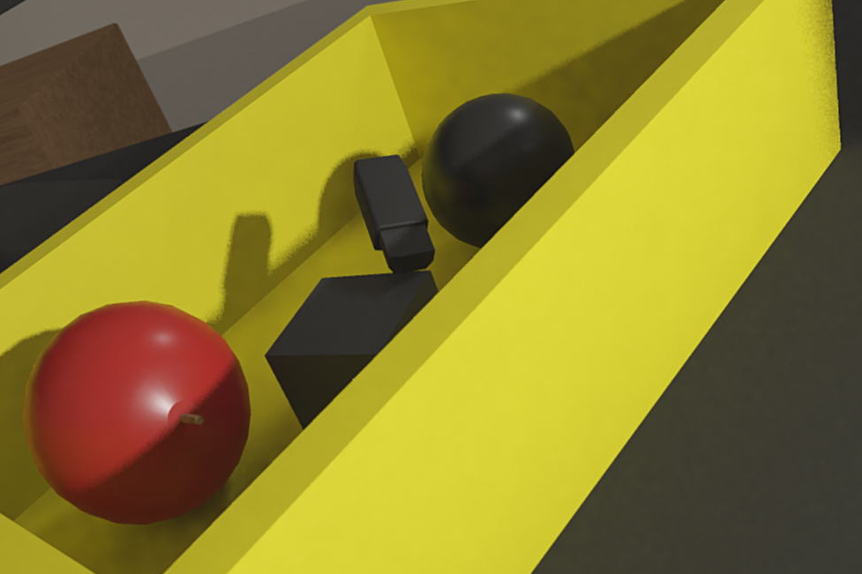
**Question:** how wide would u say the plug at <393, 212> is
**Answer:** Looks like 1.9 cm.

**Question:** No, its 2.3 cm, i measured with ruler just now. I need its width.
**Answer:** It's 2.3 cm, as stated.

